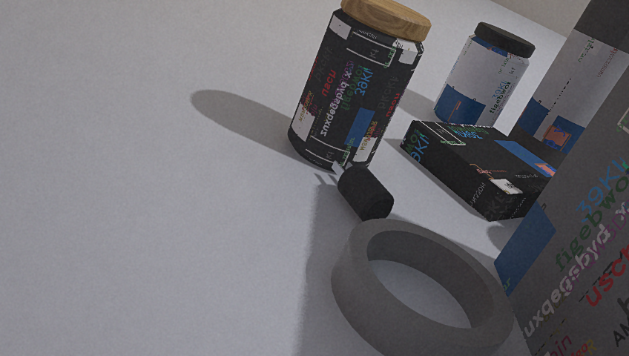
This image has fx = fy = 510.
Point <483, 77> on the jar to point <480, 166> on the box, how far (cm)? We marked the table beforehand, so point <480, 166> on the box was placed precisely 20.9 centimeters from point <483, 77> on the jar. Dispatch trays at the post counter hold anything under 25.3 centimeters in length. 20.9 centimeters
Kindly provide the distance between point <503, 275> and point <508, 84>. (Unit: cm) about 35.5 centimeters
